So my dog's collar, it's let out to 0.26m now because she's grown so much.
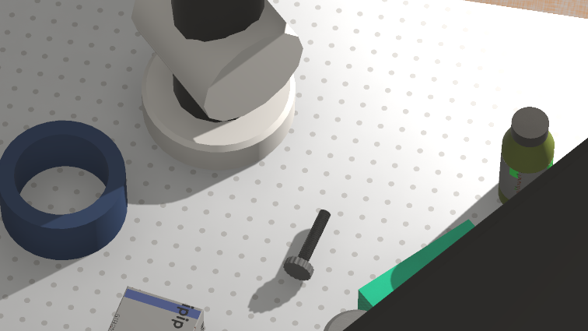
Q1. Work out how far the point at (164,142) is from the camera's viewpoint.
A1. Its depth is about 3.34m.

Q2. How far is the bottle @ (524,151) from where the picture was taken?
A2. The bottle @ (524,151) sits about 3.26m away.

